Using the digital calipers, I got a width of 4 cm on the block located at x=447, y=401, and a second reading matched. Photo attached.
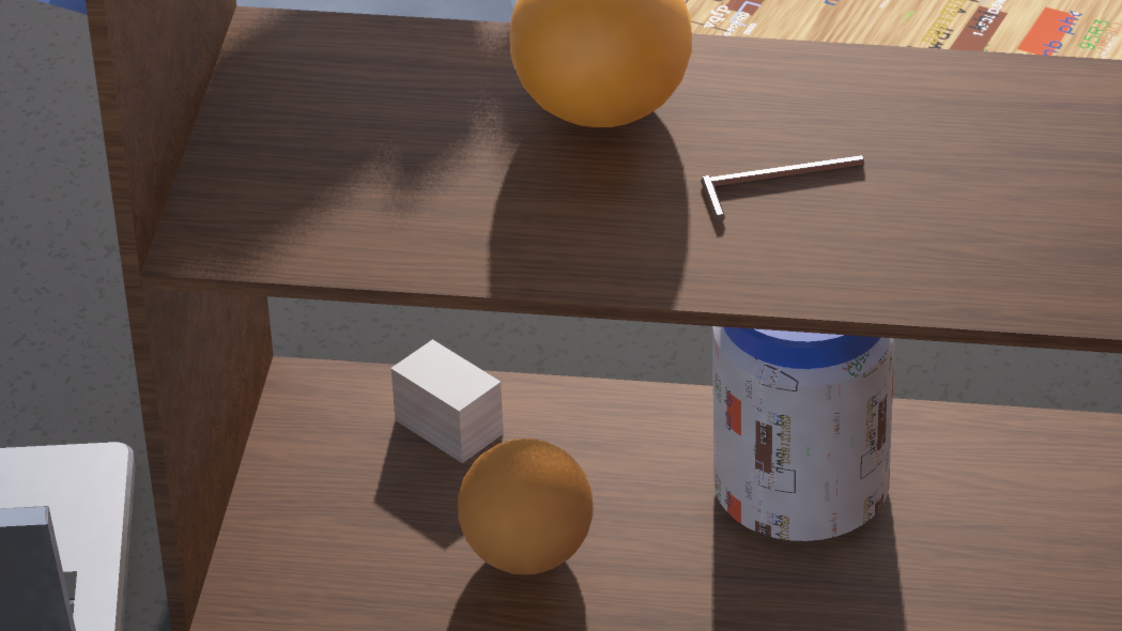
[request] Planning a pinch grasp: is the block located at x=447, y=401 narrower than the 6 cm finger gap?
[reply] yes
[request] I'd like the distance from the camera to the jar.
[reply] 153 cm
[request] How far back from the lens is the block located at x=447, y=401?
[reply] 160 cm
